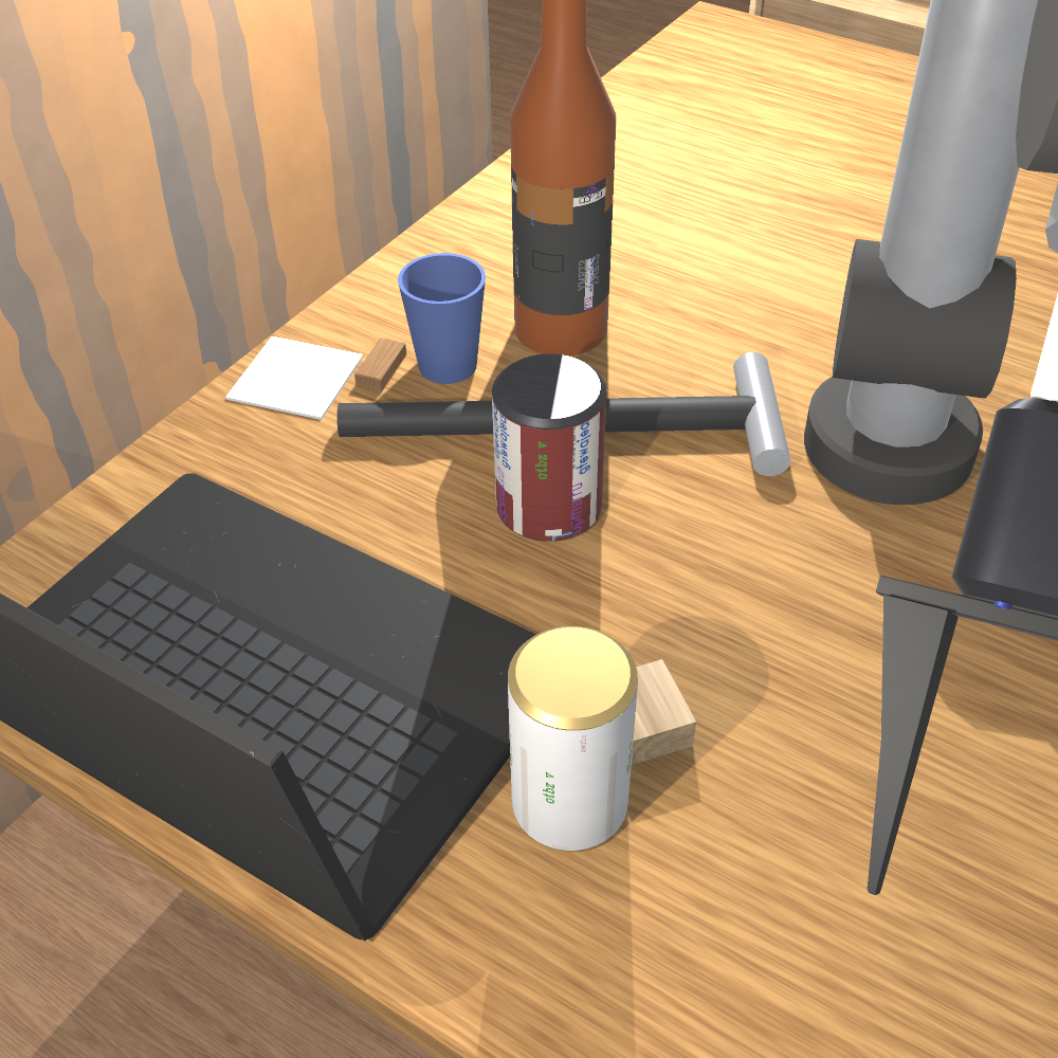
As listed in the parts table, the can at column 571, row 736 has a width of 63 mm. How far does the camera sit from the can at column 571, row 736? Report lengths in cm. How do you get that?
True span = 6.3 cm (given)
Opposite edges: (510, 739), (633, 739)
Span in the image = 633 - 510 = 123 px
Focal length ~ 1290 px
Depth = focal length * true span / span in the image = 1290 * 6.3 / 123 = 66.1 cm
